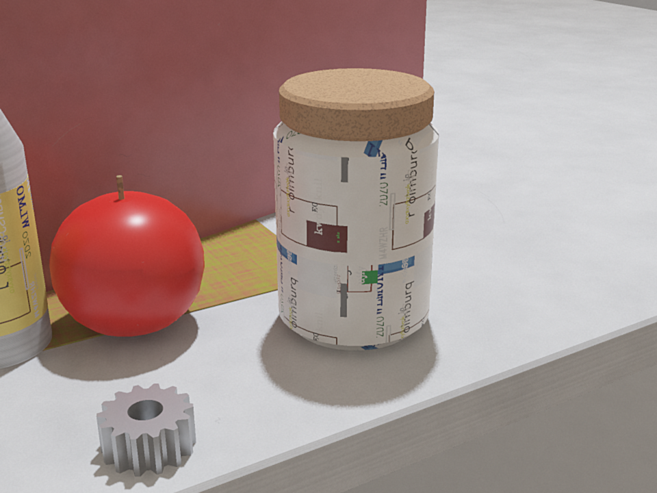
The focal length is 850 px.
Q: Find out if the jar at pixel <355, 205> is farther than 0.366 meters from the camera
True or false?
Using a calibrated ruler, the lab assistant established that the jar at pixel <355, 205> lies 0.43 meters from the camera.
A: true
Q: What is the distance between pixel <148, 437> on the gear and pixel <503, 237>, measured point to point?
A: 0.331 meters
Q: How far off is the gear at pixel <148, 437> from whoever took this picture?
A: 0.373 meters
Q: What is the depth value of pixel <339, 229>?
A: 0.436 meters
